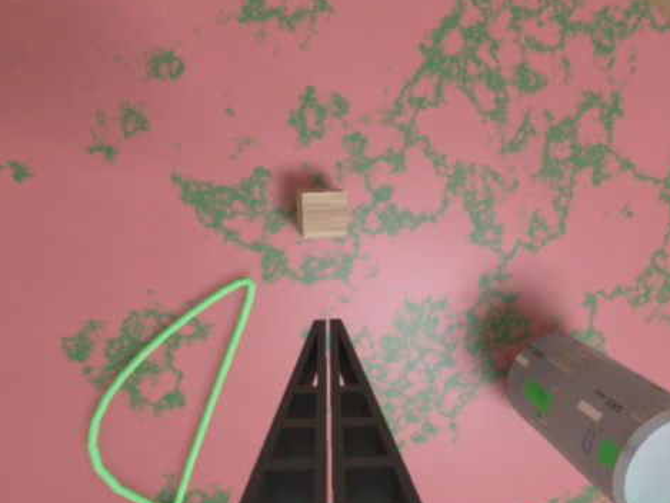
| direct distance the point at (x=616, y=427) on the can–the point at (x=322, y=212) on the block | 20.4 centimeters |
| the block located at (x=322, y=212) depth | 25.9 centimeters |
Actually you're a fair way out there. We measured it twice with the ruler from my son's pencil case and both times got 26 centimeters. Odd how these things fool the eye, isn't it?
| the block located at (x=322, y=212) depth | 26 centimeters |
